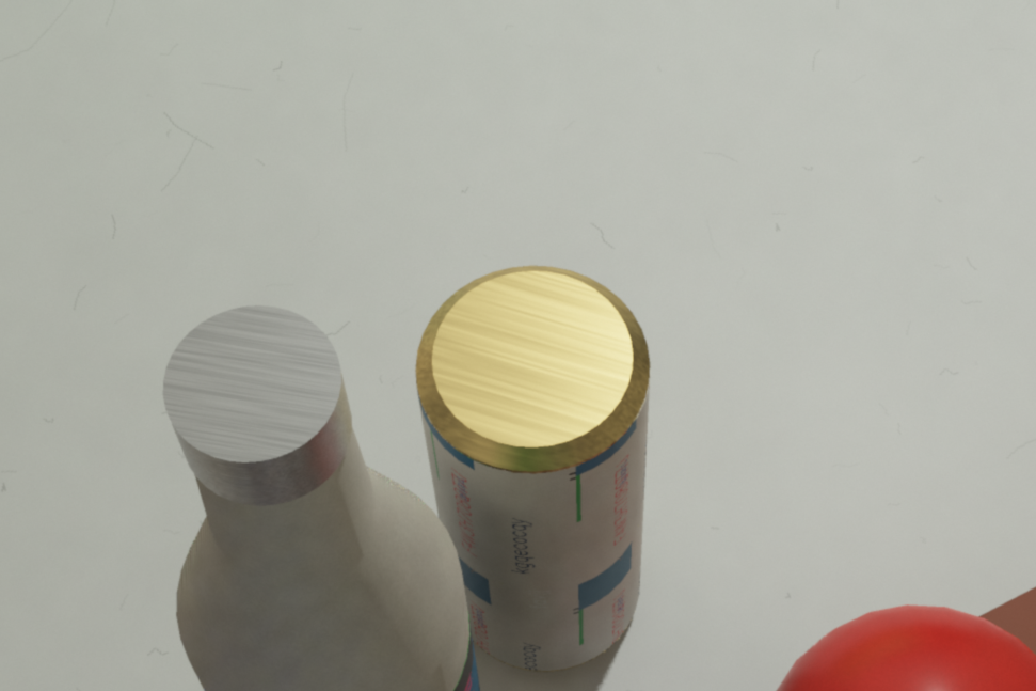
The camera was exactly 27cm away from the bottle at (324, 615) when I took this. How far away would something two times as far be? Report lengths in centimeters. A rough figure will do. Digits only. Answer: 54
